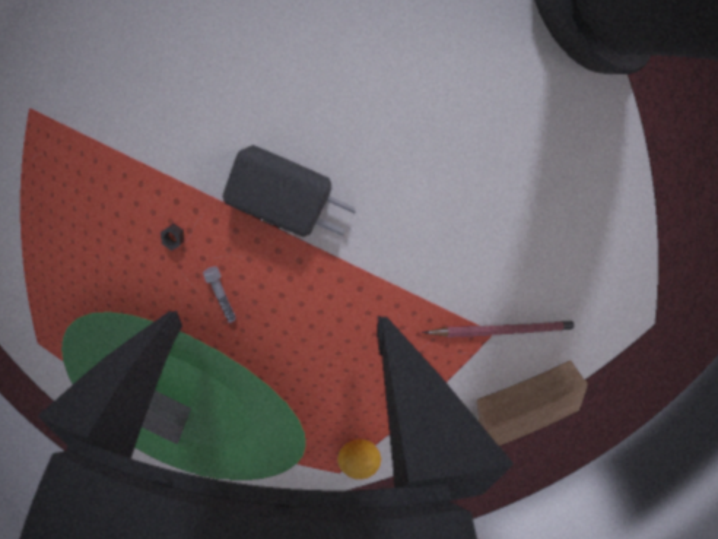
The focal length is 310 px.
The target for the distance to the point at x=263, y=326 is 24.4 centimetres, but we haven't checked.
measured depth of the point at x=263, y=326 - 19.3 centimetres.
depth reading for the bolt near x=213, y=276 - 16.3 centimetres.
